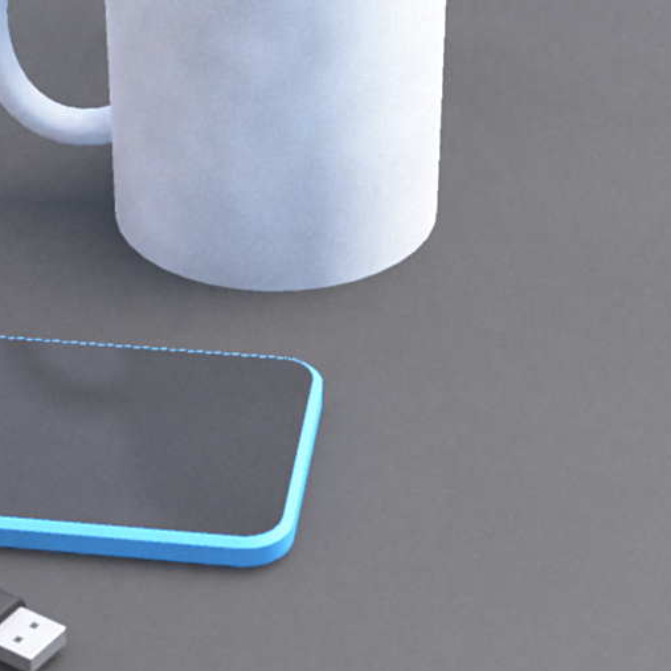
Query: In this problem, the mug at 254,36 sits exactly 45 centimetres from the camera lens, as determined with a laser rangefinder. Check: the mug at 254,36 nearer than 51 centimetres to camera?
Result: Yes.
